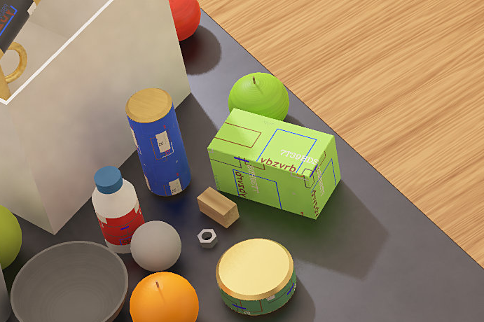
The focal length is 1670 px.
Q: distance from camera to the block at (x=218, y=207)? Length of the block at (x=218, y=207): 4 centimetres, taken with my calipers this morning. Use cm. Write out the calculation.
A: Actual size: about 4.0 cm (from the question)
Opposite edges: (200, 195), (236, 219)
Apparent size = sqrt((236 - 200)^2 + (219 - 195)^2) = 43 px
Distance from the camera = focal length * actual size / apparent size = 1670 * 4.0 / 43 = 155.3 cm
